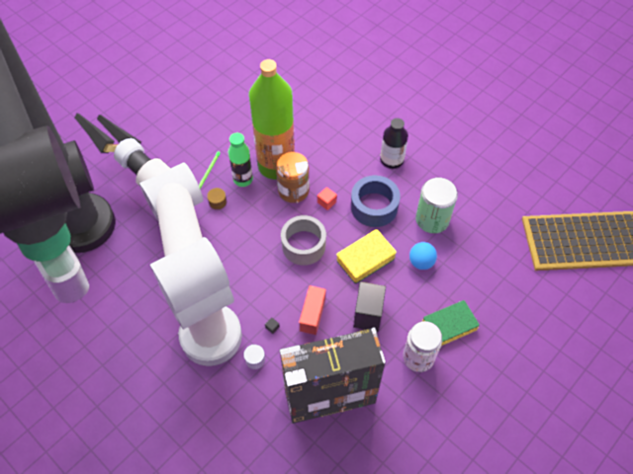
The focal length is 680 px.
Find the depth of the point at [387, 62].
The range from the camera to the point at [387, 62] is 68.3 inches.
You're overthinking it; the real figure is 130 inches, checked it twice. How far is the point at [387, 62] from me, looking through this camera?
The depth of the point at [387, 62] is 130 inches.
